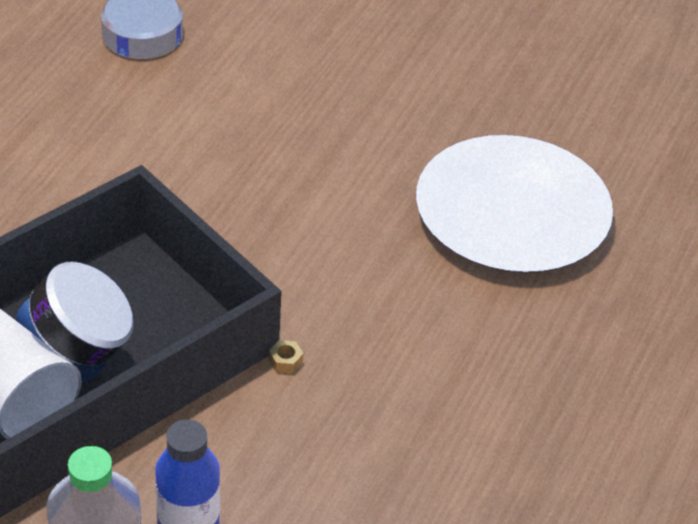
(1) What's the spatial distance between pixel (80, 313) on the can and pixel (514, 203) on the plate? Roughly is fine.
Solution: 0.5 m
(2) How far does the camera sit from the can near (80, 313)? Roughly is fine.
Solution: 1.4 m
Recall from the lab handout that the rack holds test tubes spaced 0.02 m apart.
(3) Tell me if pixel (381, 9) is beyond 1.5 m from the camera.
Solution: yep
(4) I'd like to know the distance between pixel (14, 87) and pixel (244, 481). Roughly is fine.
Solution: 0.5 m
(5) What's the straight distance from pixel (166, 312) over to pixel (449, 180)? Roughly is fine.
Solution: 0.3 m
